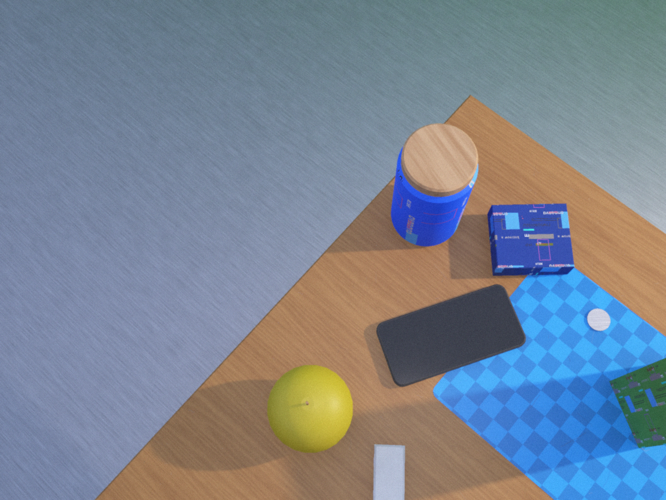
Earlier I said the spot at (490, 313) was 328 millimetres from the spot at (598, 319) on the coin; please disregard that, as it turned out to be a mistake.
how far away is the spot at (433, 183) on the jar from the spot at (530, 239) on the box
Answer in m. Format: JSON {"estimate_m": 0.166}
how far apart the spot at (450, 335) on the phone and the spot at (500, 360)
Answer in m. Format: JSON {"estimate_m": 0.058}
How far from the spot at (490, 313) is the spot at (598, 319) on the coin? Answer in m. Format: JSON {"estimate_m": 0.114}
